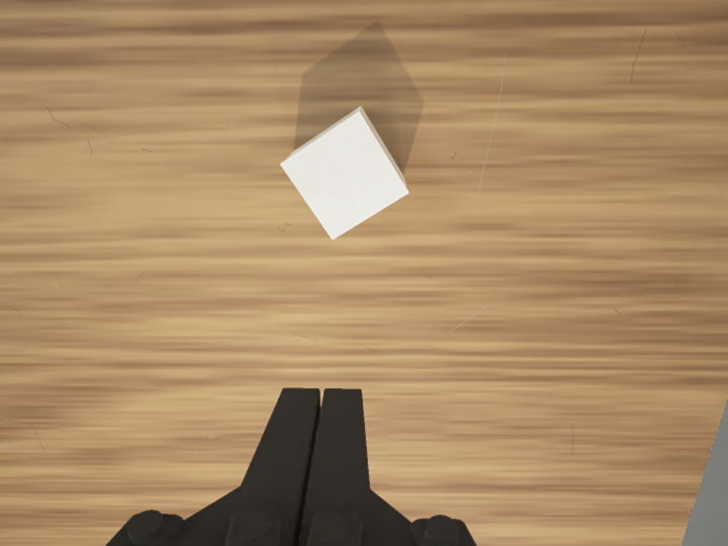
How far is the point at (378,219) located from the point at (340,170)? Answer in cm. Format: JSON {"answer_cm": 4.6}
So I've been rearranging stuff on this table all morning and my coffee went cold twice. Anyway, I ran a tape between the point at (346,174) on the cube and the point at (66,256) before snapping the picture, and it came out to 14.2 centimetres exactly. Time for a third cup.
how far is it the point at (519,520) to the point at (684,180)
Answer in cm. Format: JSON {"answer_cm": 20}
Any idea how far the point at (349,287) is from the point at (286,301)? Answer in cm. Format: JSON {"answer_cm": 3.1}
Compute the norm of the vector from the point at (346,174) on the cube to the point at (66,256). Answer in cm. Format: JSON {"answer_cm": 14.2}
